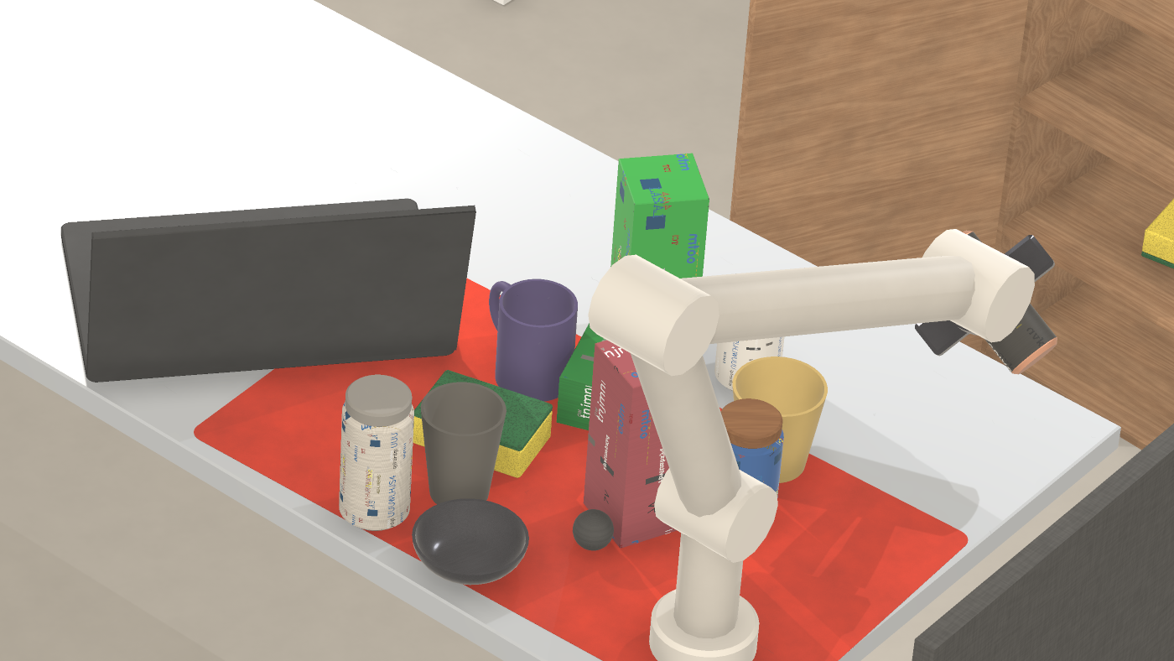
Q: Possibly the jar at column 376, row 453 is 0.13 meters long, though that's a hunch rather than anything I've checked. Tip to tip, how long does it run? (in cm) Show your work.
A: Distance from the camera ≈ 443.3 cm
Opposite edges: (374, 530), (379, 375)
Size in the image = √((379 − 374)² + (530 − 375)²) = 155 px
Focal length ≈ 4910 px
Physical size = distance from the camera × size in the image ÷ focal length = 443.3 × 155 ÷ 4910 = 14.0 cm
